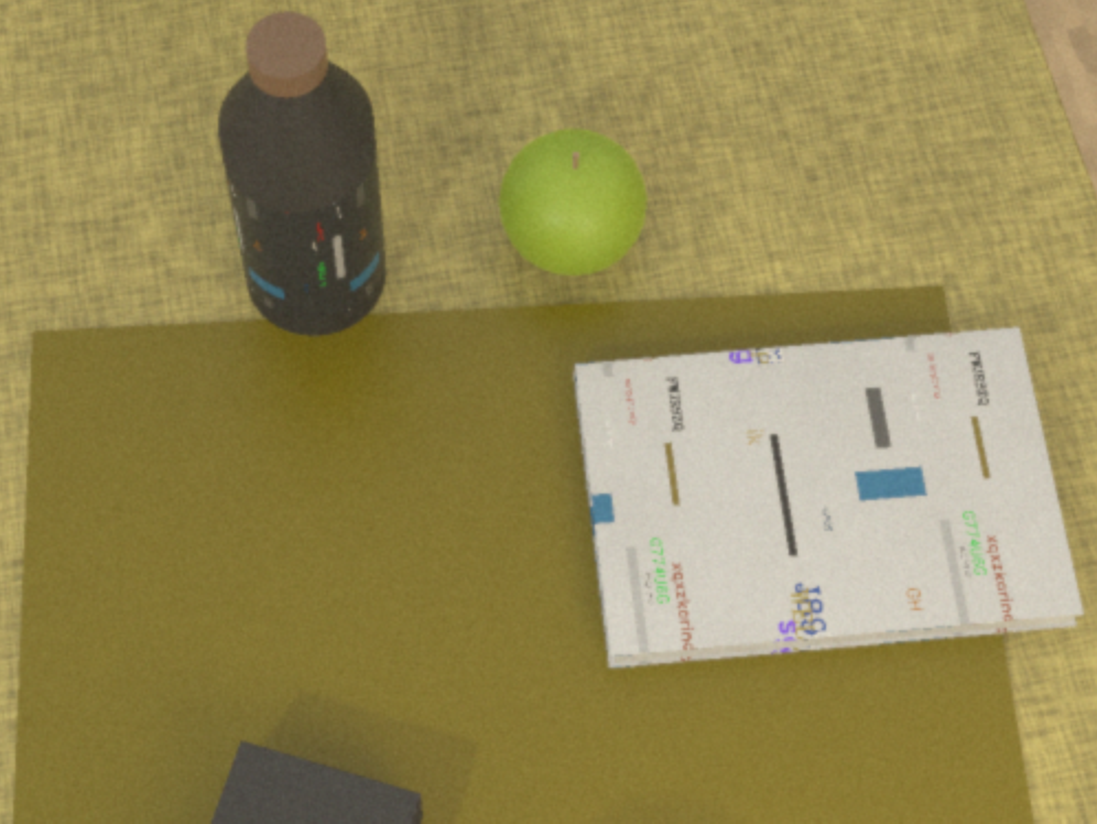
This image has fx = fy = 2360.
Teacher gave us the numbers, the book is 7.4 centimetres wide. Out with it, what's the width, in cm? 7.4 centimetres
